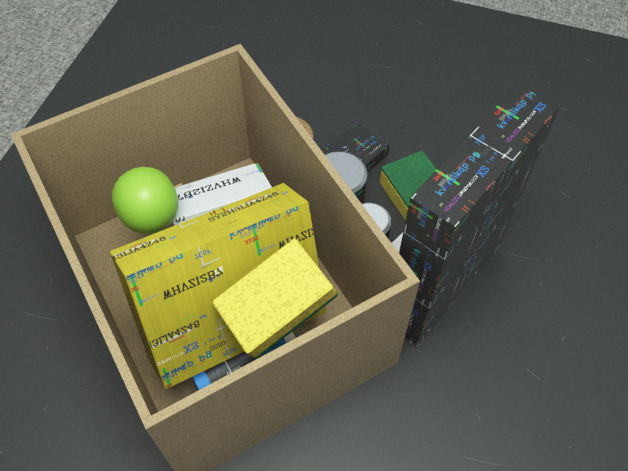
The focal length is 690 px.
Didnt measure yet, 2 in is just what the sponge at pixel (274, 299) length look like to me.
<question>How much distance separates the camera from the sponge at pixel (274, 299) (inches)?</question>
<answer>29 in.</answer>
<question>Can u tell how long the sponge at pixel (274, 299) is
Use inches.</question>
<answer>4.5 in.</answer>
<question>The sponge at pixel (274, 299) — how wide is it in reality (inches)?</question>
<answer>3.1 in.</answer>
